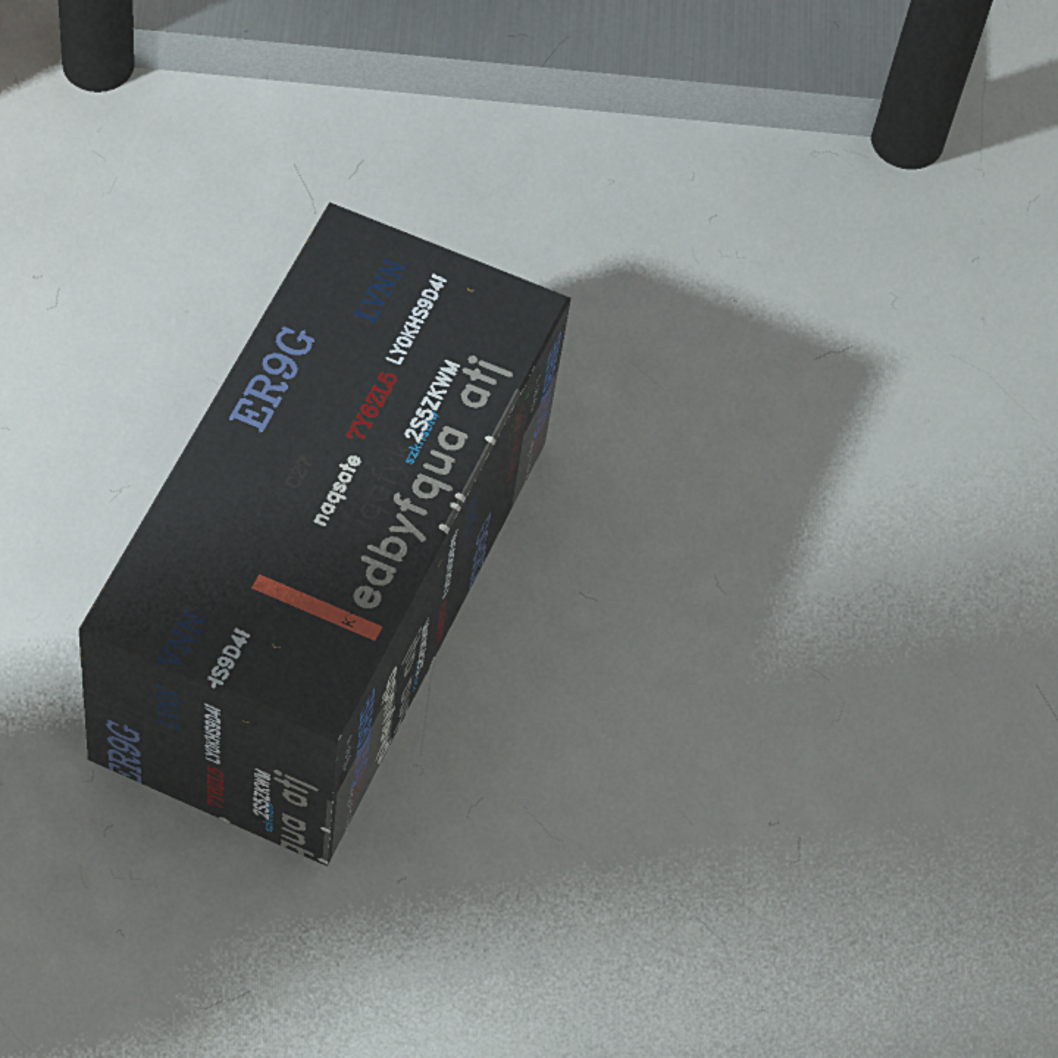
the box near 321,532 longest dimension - 14 centimetres.
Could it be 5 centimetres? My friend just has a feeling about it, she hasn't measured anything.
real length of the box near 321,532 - 14 centimetres.
